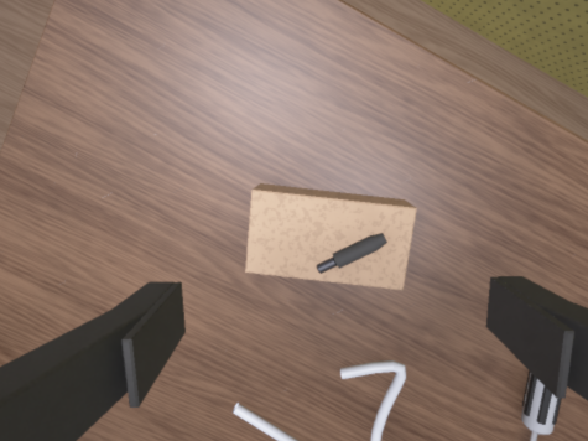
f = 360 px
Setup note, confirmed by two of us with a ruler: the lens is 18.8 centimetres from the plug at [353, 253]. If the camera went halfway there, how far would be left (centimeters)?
It works out to 9.4 centimetres.
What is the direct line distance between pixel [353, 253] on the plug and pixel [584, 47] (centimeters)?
It comes to 86.7 centimetres.
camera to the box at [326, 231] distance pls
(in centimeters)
That's 19.6 centimetres.
